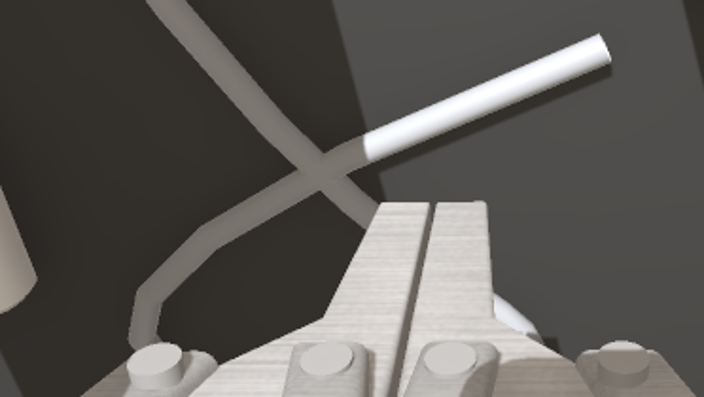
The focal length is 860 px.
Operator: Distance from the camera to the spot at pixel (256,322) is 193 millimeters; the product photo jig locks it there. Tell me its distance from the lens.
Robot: 193 millimeters from the camera.
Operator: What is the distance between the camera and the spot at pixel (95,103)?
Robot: That's 174 millimeters.
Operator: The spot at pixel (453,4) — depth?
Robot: That's 151 millimeters.
